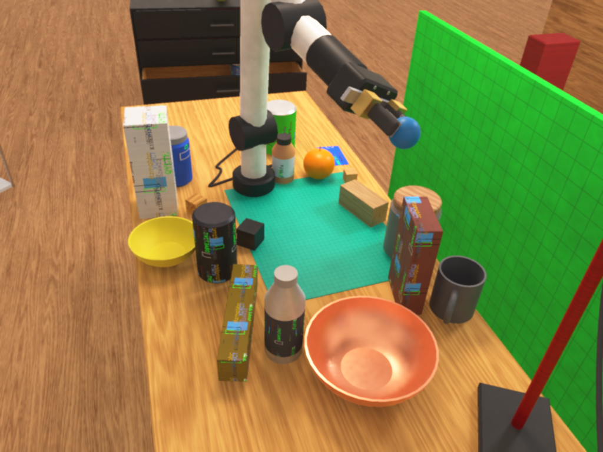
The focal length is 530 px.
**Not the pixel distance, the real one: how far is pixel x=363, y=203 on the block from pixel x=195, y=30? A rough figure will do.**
roughly 169 cm

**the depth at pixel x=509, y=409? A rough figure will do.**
The depth is 68 cm.

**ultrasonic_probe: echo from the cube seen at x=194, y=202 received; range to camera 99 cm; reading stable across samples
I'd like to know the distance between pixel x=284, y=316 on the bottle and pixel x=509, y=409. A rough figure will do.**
Straight line: 31 cm.

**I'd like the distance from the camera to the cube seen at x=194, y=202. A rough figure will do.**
99 cm from the camera.

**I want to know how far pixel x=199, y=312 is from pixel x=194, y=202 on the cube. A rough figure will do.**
It comes to 26 cm.

